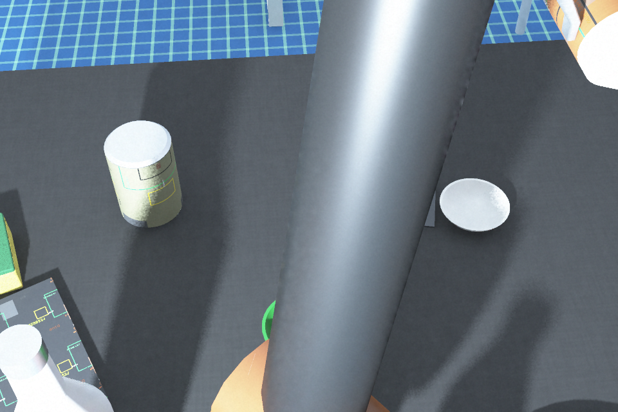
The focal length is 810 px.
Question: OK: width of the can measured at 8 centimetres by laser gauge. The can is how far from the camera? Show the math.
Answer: Real span ~ 8.0 cm (from the question)
Edges: (112, 182), (175, 166)
Apparent span = sqrt((175 - 112)**2 + (182 - 166)**2) = 65 px
Depth = focal length * real span / apparent span = 810 * 8.0 / 65 = 99.7 cm
